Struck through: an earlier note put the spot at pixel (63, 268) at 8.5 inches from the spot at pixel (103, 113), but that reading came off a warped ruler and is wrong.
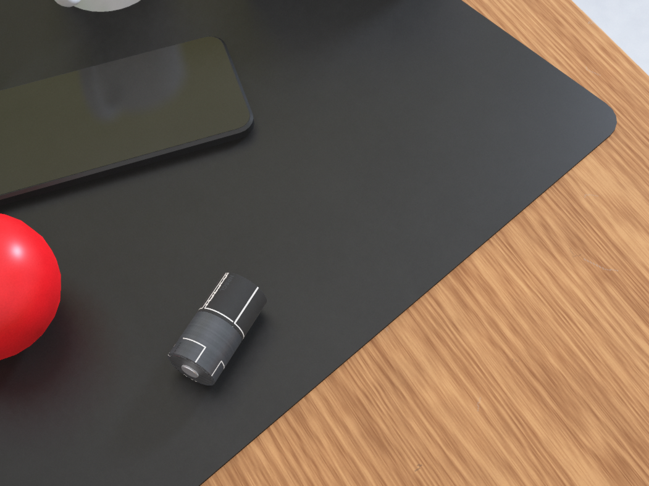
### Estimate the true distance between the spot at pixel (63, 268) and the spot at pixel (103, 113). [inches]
approximately 3.9 inches

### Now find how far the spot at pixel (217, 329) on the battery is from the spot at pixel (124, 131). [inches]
approximately 5.8 inches

